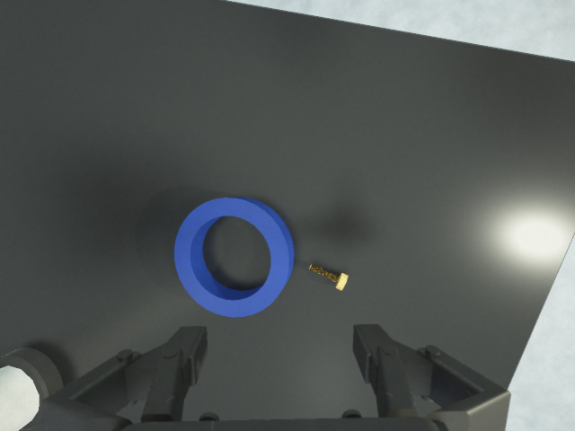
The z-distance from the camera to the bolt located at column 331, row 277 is 25.4 centimeters.
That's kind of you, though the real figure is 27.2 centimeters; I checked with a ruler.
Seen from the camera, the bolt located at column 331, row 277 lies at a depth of 27.2 centimeters.
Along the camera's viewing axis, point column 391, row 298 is 27.3 centimeters out.
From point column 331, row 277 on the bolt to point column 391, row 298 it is 6 centimeters.
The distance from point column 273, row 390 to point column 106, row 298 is 21.7 centimeters.
